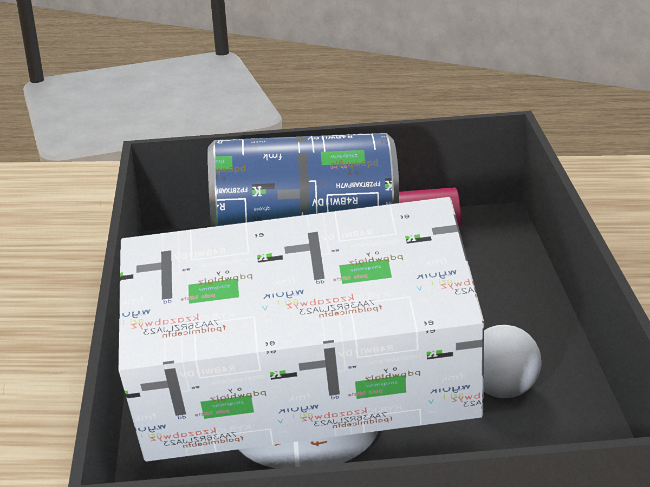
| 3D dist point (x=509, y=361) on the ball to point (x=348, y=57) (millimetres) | 3244 |
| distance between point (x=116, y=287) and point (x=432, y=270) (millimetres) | 219 |
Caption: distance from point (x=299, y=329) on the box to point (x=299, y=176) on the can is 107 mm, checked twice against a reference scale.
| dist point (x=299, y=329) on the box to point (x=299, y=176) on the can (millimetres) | 107 |
